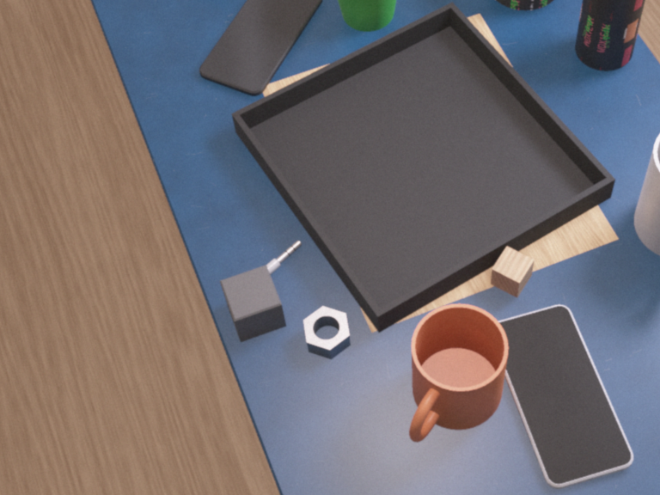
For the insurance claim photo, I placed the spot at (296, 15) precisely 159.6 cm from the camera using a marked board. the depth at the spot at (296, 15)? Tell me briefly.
Based on your figure, 159.6 cm.
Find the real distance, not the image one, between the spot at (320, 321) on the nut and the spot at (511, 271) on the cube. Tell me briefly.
22.9 cm
